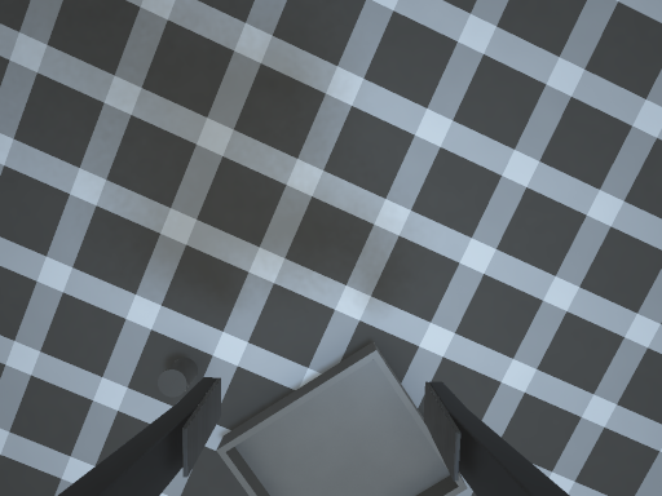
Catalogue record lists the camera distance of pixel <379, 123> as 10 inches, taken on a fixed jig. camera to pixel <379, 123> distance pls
10 inches.

